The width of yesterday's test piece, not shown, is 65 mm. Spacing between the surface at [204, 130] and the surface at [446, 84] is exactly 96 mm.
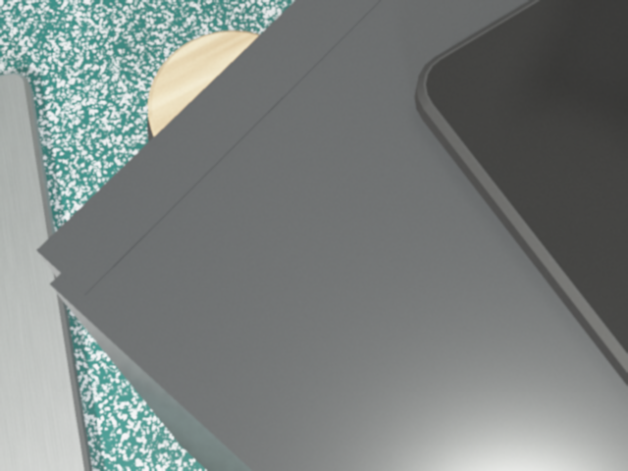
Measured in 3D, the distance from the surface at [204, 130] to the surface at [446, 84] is 96 mm.
